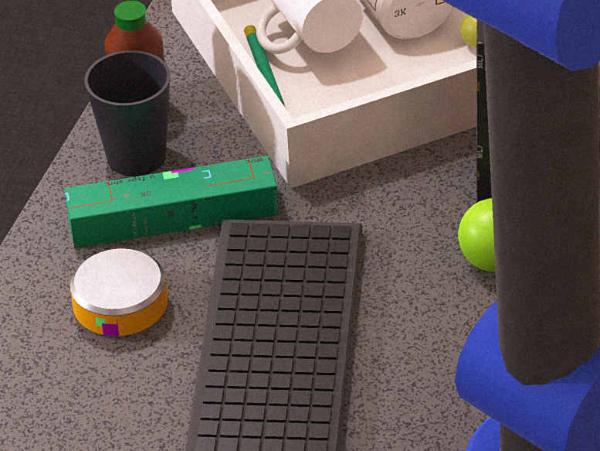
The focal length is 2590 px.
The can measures 0.08 meters across.
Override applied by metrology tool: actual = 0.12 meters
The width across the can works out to 0.12 meters.
